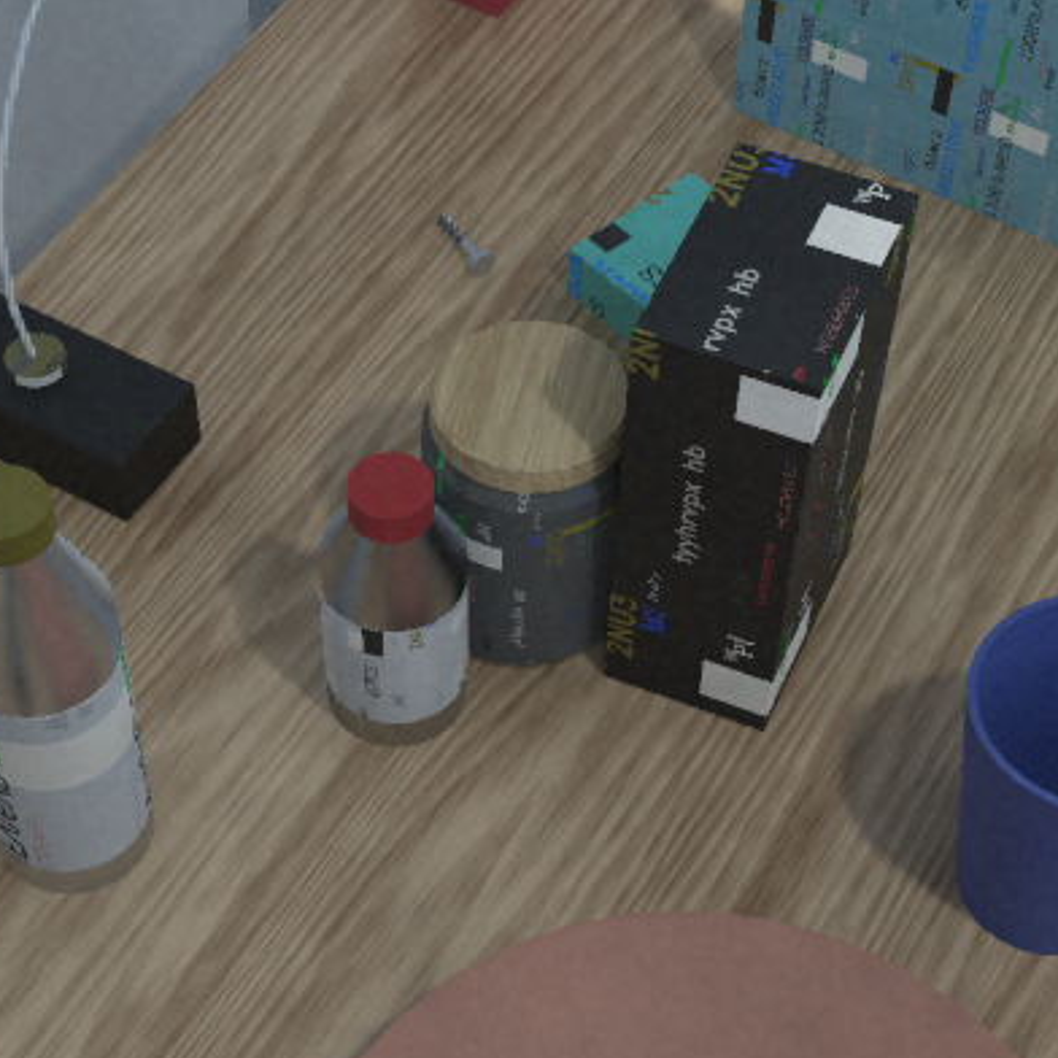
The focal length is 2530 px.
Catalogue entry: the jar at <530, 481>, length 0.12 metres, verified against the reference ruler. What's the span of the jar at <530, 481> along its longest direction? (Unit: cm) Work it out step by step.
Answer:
True span = 12.0 cm (as stated)
So the length is 12.0 cm.
